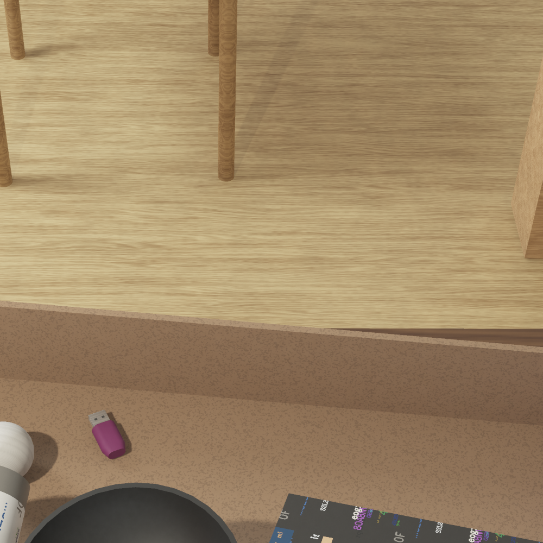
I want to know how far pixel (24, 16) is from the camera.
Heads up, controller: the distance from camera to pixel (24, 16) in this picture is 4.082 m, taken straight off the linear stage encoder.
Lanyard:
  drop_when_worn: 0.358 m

4.082 m

